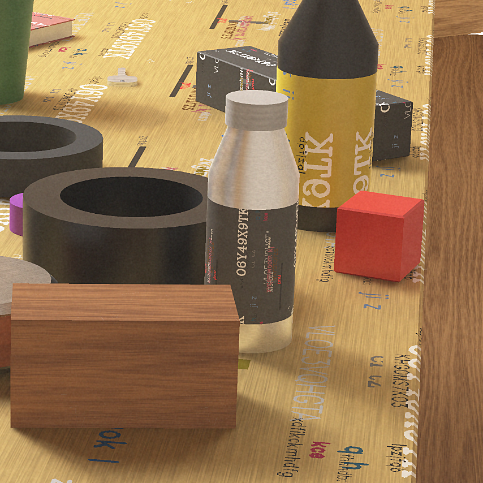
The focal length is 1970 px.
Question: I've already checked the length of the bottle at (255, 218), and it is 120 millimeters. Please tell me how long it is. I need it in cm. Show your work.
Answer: True size = 12.0 cm (as stated)
No estimate is needed, so the answer is 12.0 cm.
